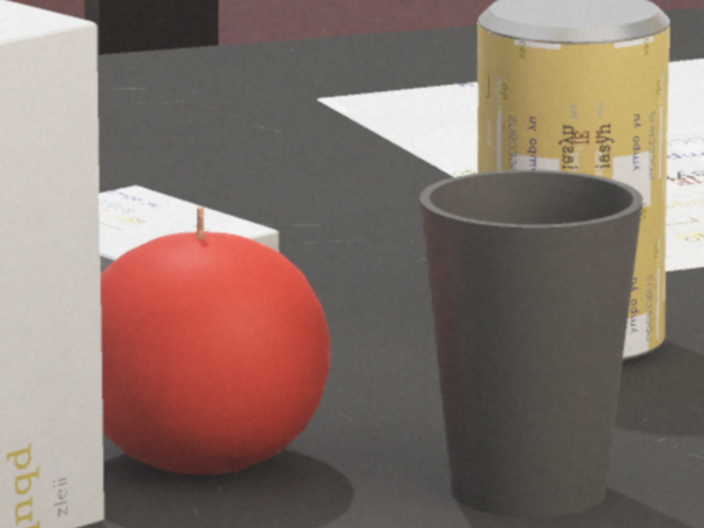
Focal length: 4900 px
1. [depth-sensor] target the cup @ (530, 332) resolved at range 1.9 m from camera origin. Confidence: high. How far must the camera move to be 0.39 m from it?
It works out to 1.51 m.
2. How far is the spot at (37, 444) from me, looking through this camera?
The spot at (37, 444) has a depth from the camera of 1.89 m.
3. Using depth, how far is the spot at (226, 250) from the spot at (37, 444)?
Straight-line distance, the spot at (226, 250) to the spot at (37, 444): 0.12 m.
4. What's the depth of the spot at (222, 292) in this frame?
The z-distance from the camera to the spot at (222, 292) is 1.94 m.
